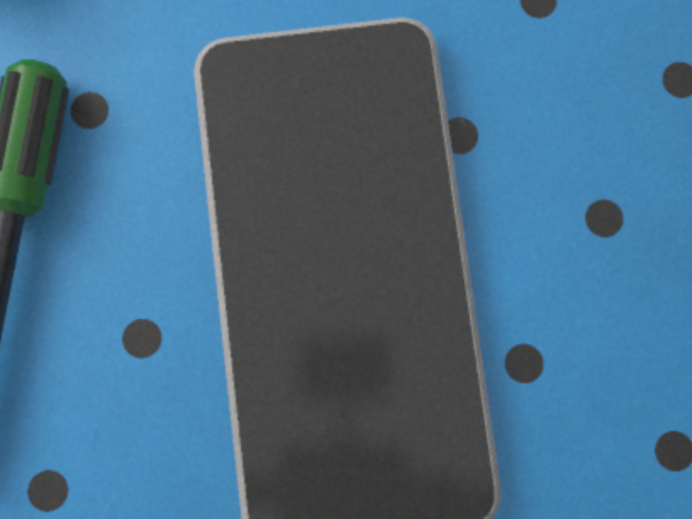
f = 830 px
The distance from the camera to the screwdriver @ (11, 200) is 22 centimetres.
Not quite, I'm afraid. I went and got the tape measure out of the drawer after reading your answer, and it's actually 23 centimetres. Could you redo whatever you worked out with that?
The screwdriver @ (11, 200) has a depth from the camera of 23 centimetres.
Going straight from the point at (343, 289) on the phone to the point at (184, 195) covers 6 centimetres.
